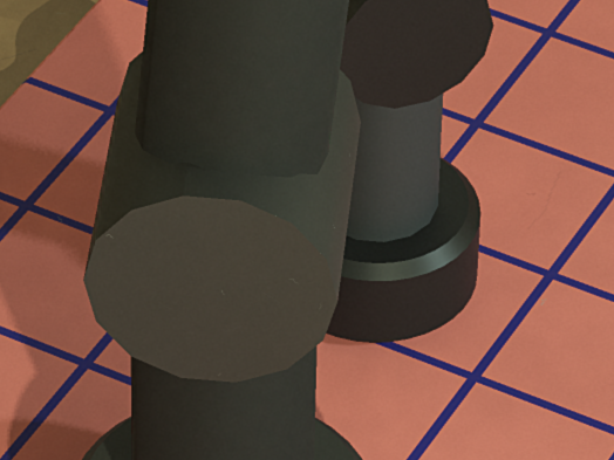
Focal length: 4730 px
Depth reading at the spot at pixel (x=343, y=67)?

1.45 meters

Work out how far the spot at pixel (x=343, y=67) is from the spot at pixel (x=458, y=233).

0.1 meters

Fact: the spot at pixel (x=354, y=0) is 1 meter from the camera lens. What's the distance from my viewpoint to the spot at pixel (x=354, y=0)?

1 meter

